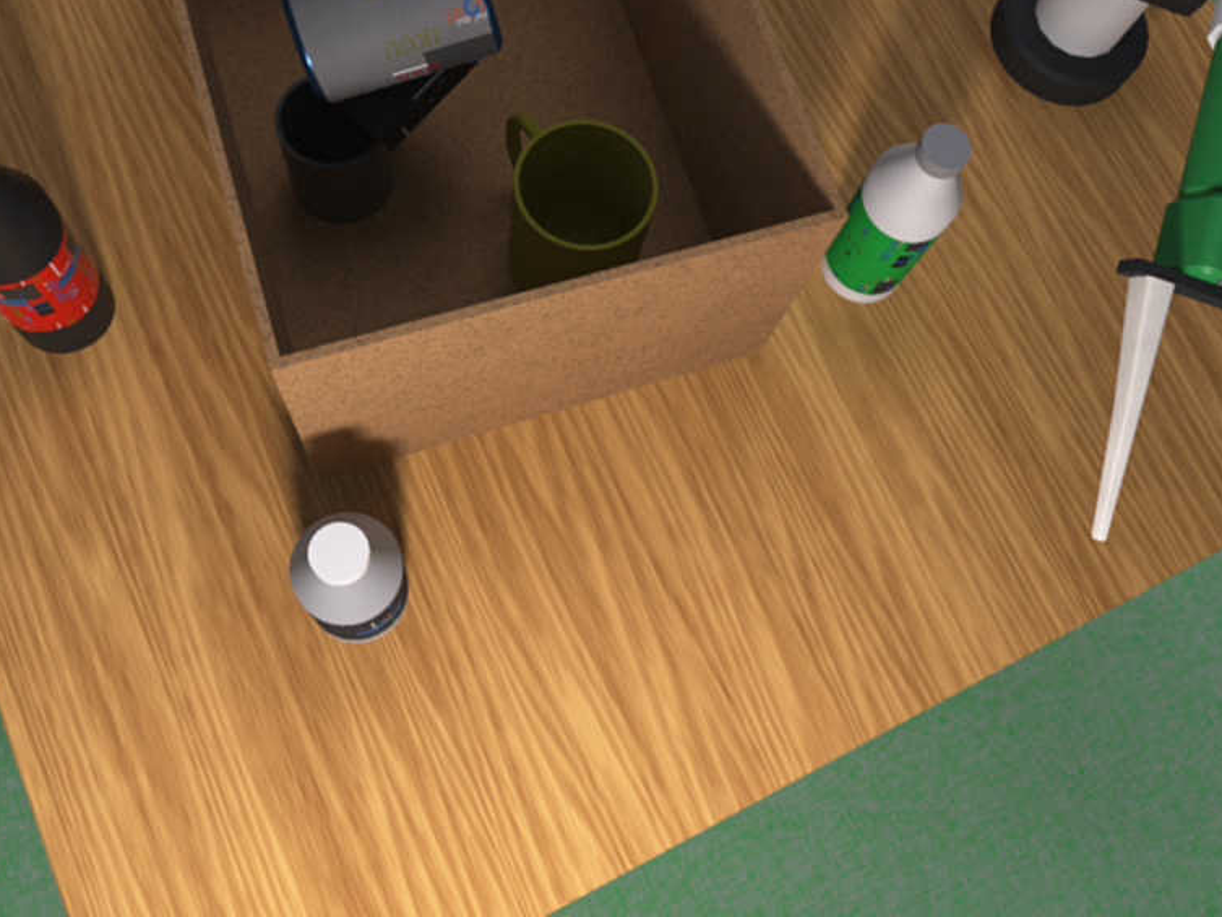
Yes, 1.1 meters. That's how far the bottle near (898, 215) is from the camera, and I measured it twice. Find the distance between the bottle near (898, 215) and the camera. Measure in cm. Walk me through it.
Depth = 110.0 cm (as stated)
No estimate is needed, so the answer is 110.0 cm.
